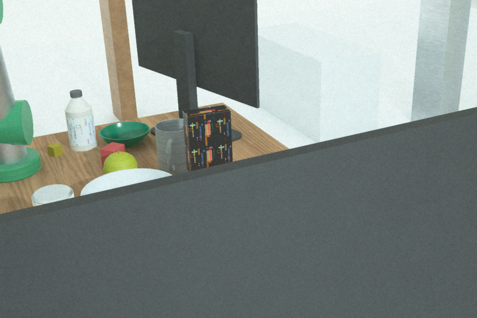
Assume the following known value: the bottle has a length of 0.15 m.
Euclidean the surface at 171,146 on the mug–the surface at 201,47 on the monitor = 0.28 m
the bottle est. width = 0.06 m
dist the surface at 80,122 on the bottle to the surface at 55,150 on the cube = 0.09 m
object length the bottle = 0.15 m
